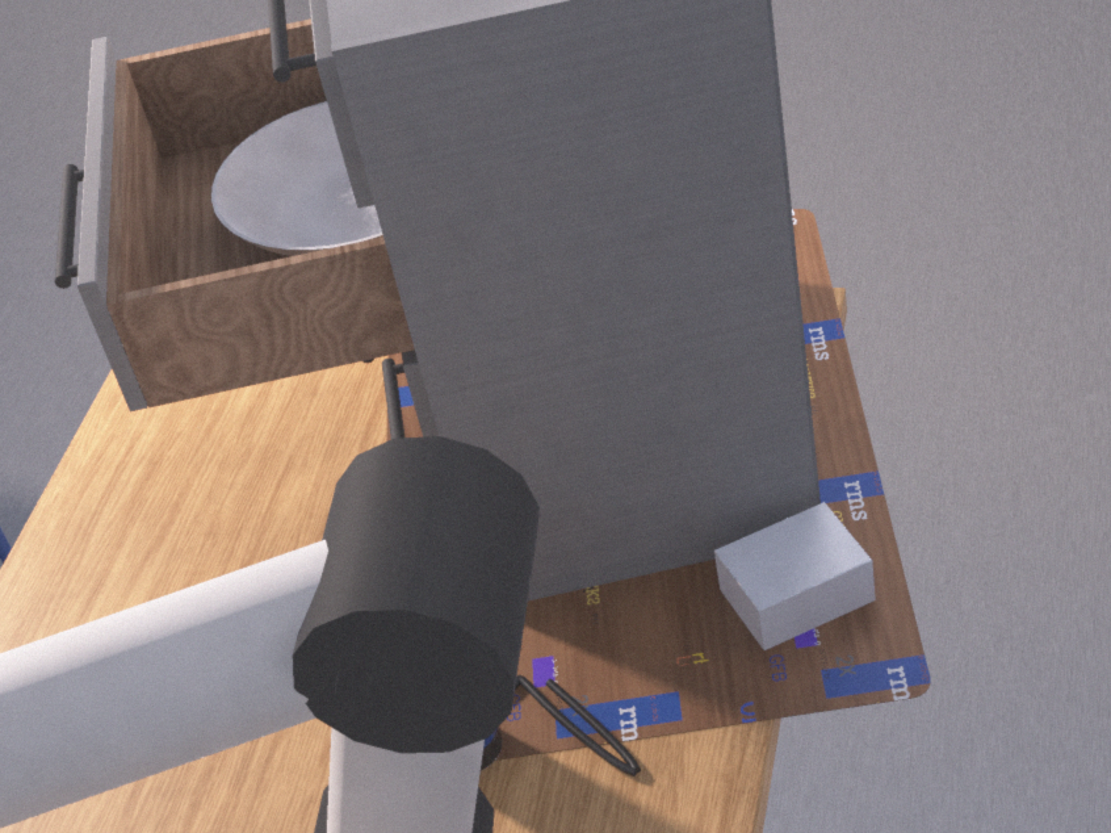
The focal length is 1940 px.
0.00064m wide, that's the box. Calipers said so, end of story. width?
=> I think there's been a mix-up: it looks like 0.1m, not 0.00064m.
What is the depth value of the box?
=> about 1.36m
